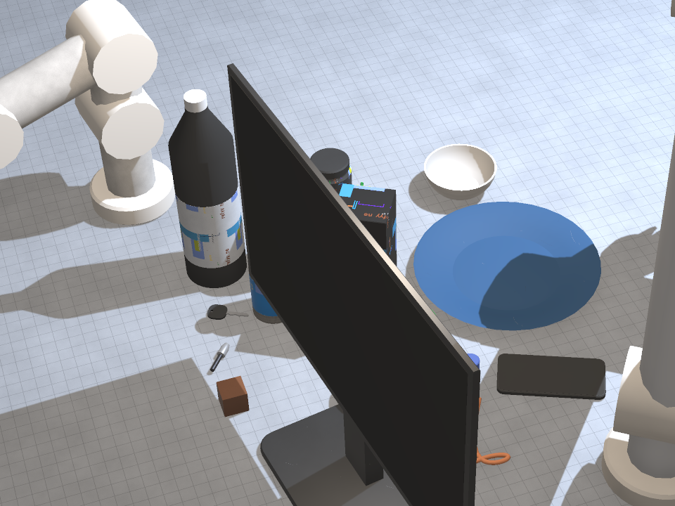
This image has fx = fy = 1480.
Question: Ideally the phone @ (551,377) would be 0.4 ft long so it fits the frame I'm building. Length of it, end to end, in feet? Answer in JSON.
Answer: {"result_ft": 0.5}

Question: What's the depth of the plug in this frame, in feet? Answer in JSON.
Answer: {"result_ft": 6.6}

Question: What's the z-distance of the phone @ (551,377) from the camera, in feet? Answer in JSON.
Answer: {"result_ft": 6.5}

